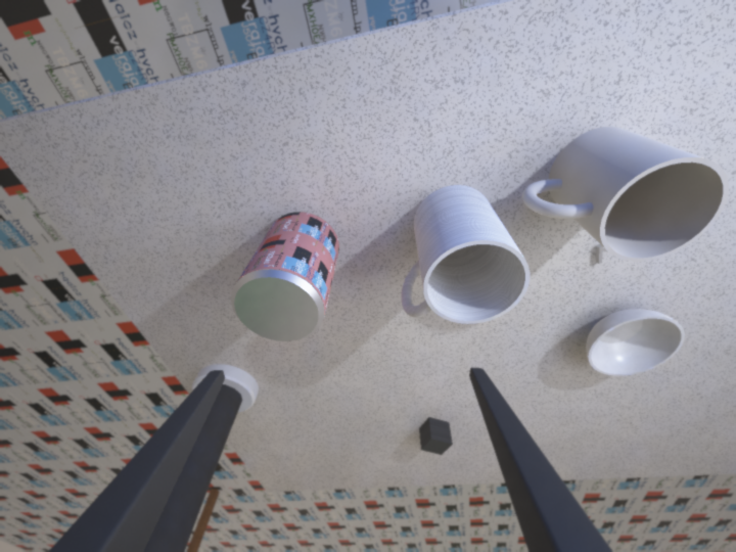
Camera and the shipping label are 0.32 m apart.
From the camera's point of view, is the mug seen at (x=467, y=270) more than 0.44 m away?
No.
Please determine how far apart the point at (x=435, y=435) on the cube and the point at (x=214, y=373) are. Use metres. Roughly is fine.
Roughly 0.45 m.
